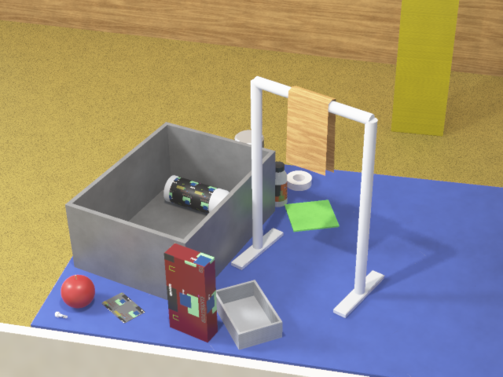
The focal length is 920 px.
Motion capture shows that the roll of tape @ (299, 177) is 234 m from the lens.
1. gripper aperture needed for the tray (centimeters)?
approx. 10 cm
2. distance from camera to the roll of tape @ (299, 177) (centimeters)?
I think there's been a mix-up: it looks like 234 cm, not 234 m.
